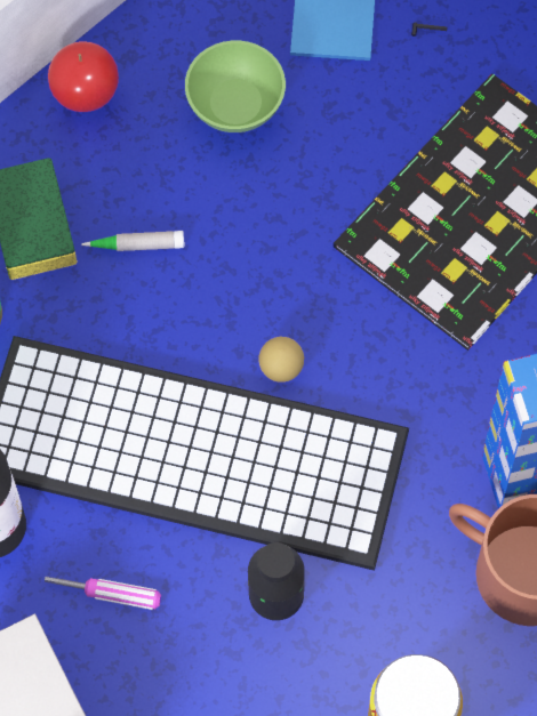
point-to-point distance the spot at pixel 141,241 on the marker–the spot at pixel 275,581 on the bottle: 0.37 m
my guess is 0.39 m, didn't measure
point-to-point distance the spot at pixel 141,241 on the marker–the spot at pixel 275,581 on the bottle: 0.37 m
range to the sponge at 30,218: 2.06 m
